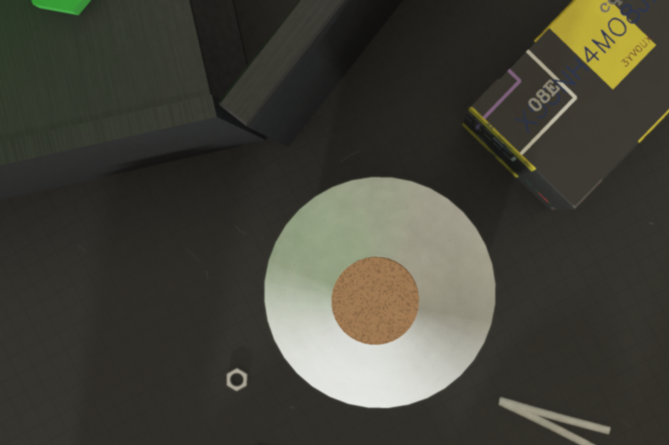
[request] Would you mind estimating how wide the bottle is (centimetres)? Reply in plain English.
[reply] Measured across, the bottle comes to 8.7 cm.
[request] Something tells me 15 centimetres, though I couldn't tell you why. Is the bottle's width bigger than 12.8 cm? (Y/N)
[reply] N
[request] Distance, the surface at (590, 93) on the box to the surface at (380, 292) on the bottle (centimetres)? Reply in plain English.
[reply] Straight-line distance, the surface at (590, 93) on the box to the surface at (380, 292) on the bottle: 18.4 cm.
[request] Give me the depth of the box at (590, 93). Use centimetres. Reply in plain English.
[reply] The box at (590, 93) has a depth from the camera of 83.6 cm.
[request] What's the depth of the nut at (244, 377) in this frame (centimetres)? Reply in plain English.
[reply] The camera is separated from the nut at (244, 377) by 99.9 cm.
